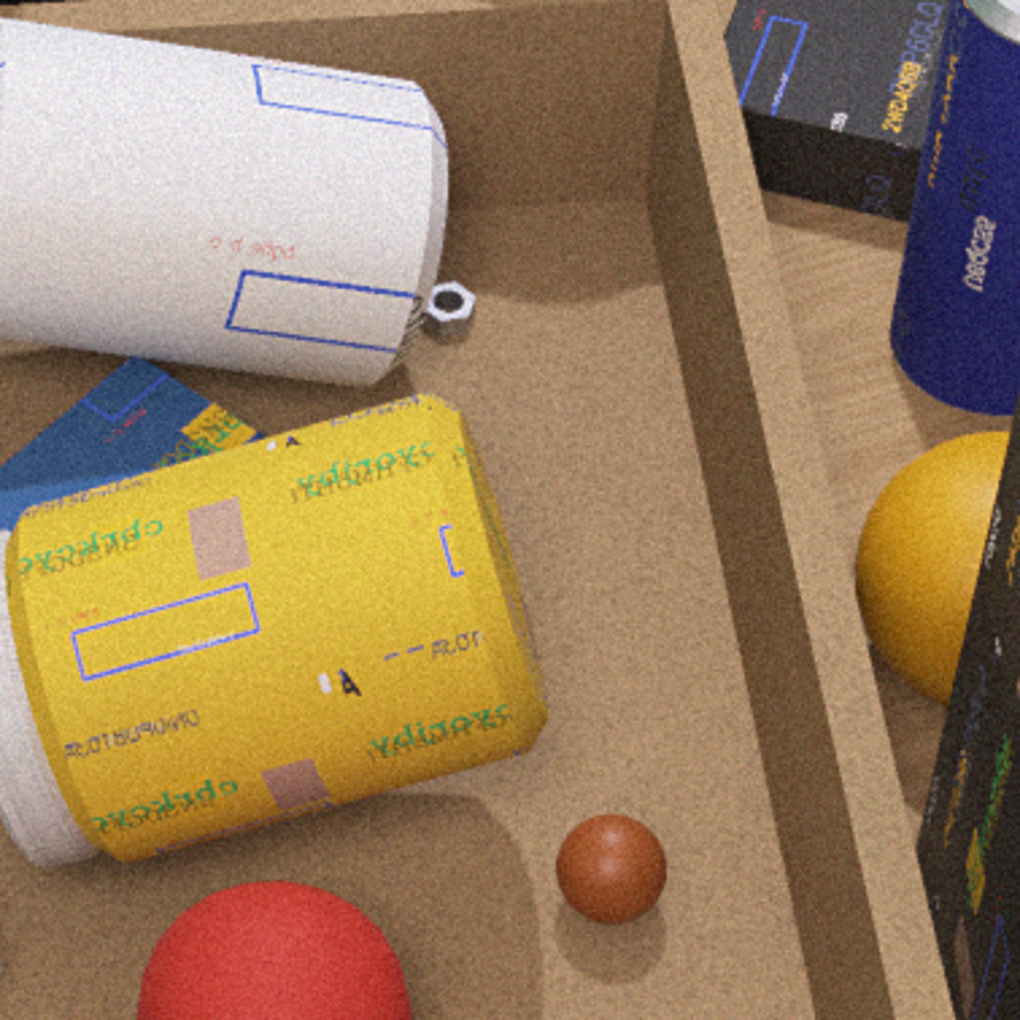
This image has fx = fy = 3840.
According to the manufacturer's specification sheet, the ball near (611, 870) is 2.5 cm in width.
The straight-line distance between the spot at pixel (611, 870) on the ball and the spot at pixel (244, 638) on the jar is 11.5 cm.
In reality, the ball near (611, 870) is 2.5 cm wide.
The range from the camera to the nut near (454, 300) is 103.5 cm.
